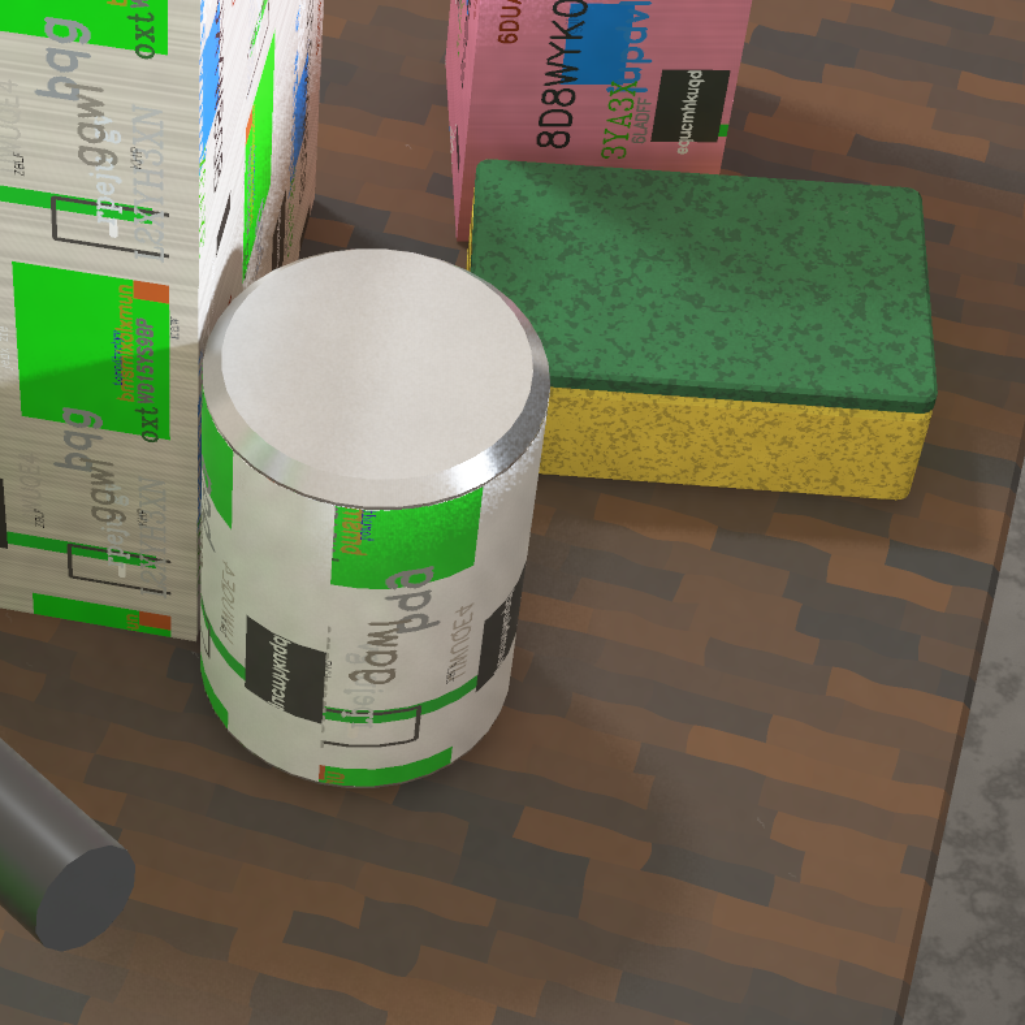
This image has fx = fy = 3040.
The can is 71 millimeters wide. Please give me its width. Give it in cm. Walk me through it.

Actual size = 7.1 cm (given)
Answer: 7.1 cm
